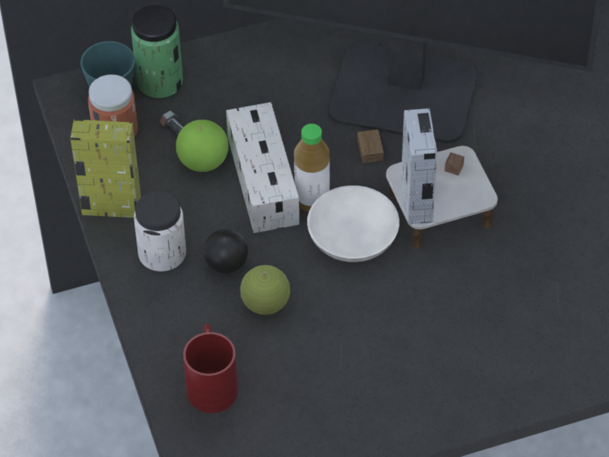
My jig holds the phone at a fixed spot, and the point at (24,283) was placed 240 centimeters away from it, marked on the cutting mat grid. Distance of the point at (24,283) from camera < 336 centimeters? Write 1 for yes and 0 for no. 1
